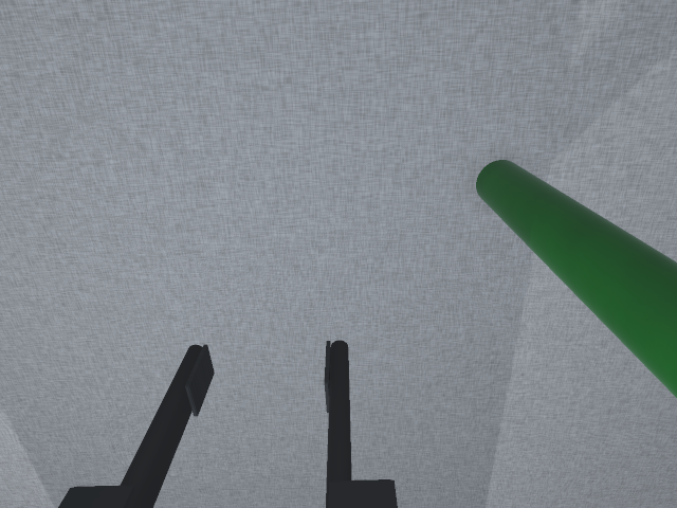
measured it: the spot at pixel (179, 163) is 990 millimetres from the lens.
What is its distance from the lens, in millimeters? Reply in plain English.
The distance between the lens and the spot at pixel (179, 163) is 990 millimetres.

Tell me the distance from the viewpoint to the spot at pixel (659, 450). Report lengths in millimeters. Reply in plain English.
The distance between the lens and the spot at pixel (659, 450) is 1384 millimetres.

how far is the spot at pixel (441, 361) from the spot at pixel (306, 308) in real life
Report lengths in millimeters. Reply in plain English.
Taking depth into account, the spot at pixel (306, 308) and the spot at pixel (441, 361) are 447 millimetres apart.

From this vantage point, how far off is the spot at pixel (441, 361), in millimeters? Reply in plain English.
The depth of the spot at pixel (441, 361) is 1237 millimetres.

